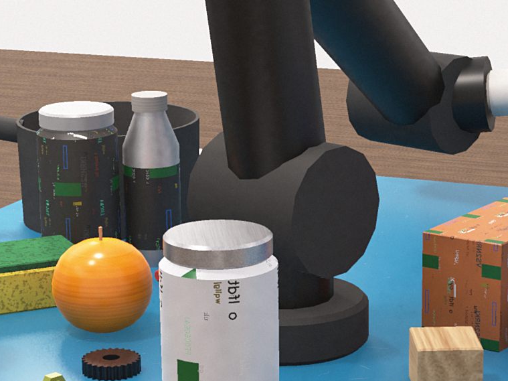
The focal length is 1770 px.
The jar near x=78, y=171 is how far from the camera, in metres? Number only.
1.46

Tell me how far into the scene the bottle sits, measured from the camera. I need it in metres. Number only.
1.48

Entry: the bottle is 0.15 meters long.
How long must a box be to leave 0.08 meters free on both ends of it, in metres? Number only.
0.31

